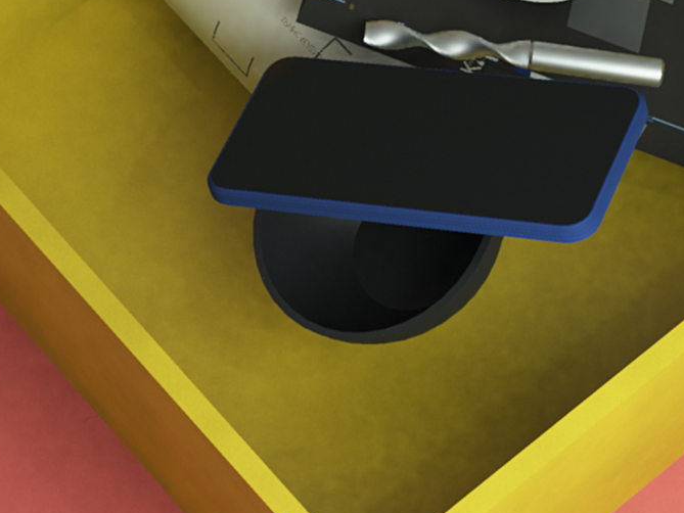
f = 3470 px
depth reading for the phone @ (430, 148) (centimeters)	121
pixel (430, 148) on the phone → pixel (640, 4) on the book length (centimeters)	14
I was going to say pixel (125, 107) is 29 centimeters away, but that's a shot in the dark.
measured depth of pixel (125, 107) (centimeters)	135
